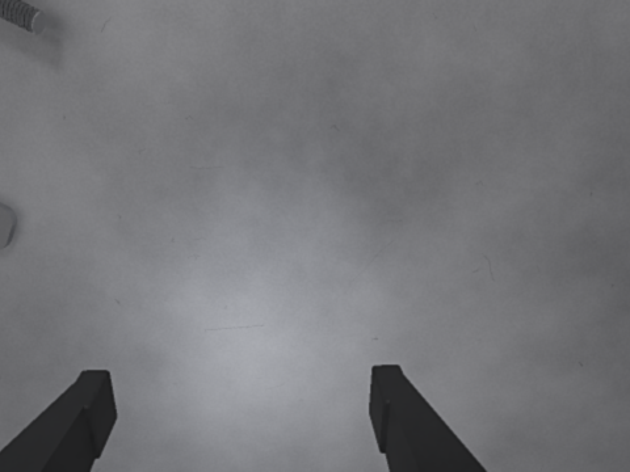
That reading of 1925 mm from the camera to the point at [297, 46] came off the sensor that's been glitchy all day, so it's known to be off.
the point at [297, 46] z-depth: 158 mm
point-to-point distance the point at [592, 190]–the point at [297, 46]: 123 mm
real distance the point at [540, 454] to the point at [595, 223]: 111 mm
